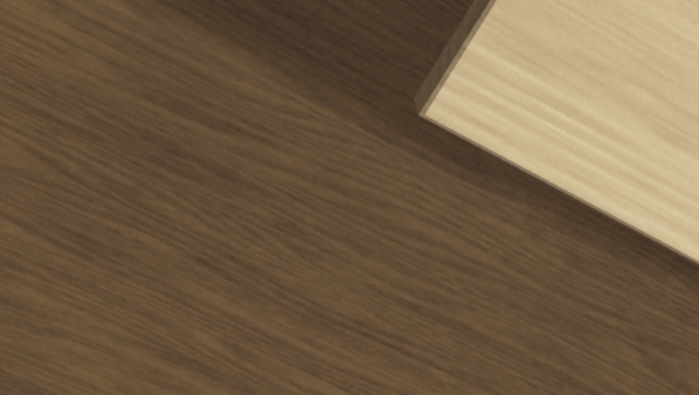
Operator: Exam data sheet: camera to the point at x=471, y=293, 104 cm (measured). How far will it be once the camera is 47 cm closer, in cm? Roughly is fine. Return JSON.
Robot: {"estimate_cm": 57}
